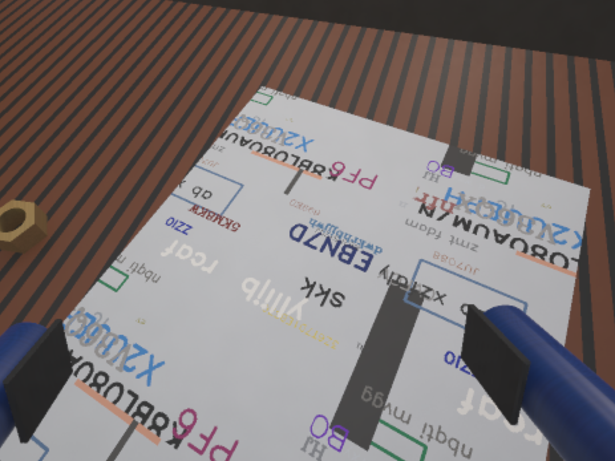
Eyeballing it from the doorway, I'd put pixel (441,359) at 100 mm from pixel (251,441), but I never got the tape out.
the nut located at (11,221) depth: 209 mm
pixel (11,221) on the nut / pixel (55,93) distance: 121 mm
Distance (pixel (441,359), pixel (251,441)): 89 mm
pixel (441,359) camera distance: 184 mm
